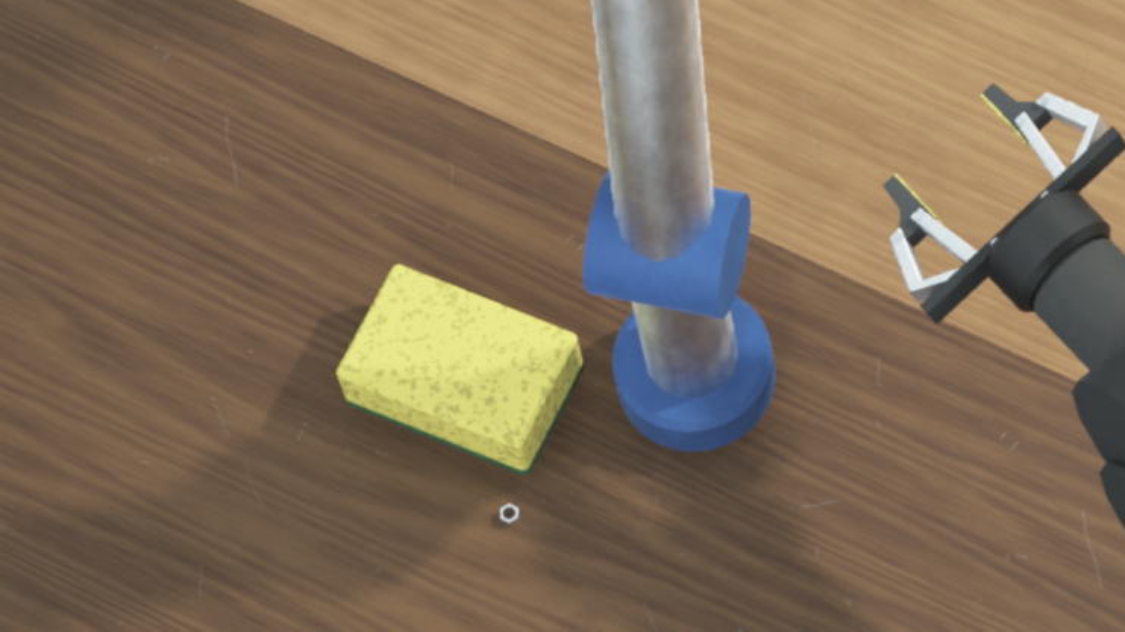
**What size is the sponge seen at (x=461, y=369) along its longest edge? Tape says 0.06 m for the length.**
0.06 m

